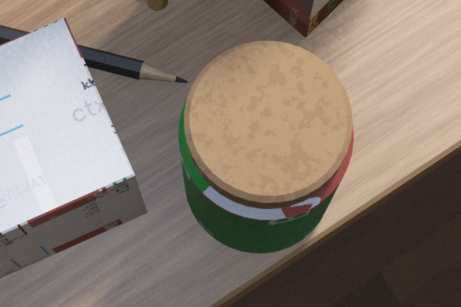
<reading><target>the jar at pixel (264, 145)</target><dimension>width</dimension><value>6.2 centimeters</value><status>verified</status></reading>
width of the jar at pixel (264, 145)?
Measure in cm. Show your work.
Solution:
Physical size ≈ 6.2 cm (your figure)
Answer: 6.2 cm
